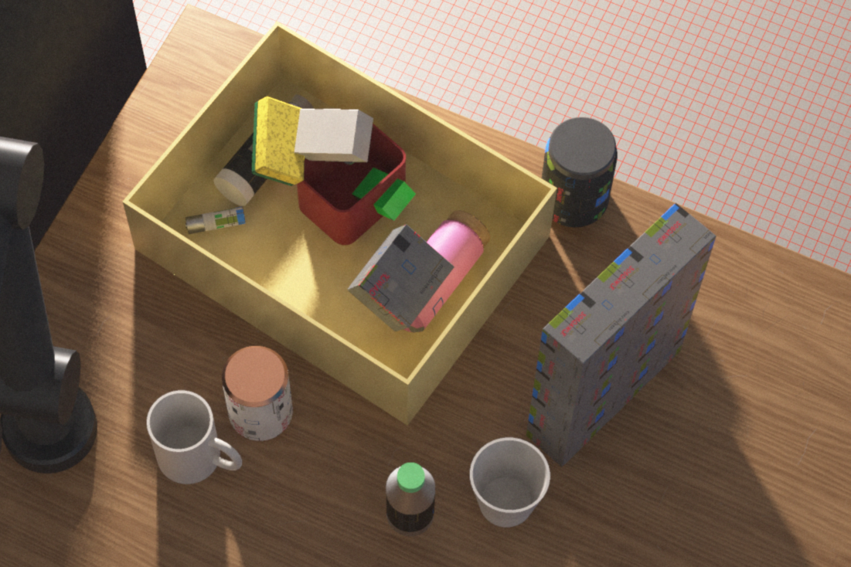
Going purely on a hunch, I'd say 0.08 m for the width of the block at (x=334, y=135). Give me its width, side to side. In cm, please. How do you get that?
Depth ≈ 234.0 cm
Opposite edges: (333, 161), (334, 110)
Span in the image = √((334 − 333)² + (161 − 110)²) = 51 px
Focal length ≈ 2020 px
True span = depth × span in the image / focal length = 234.0 × 51 / 2020 = 5.9 cm
